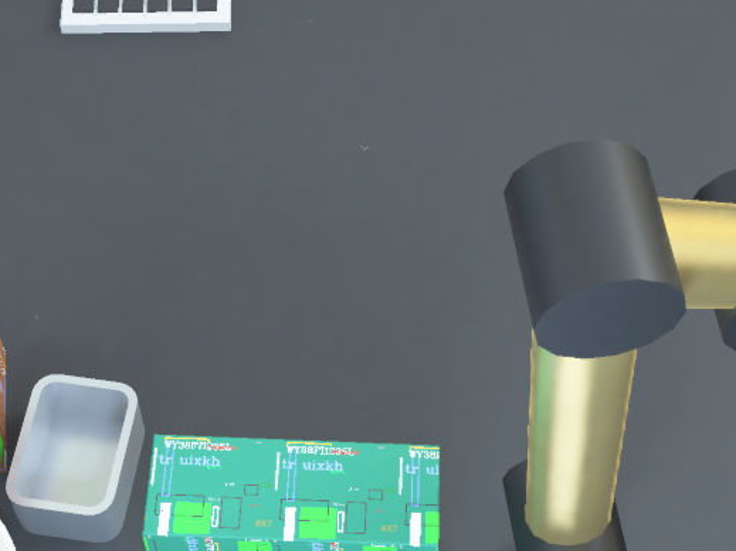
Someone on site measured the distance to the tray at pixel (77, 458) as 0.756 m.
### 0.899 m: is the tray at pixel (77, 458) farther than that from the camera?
no

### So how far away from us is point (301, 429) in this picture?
0.768 m

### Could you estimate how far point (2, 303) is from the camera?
0.803 m

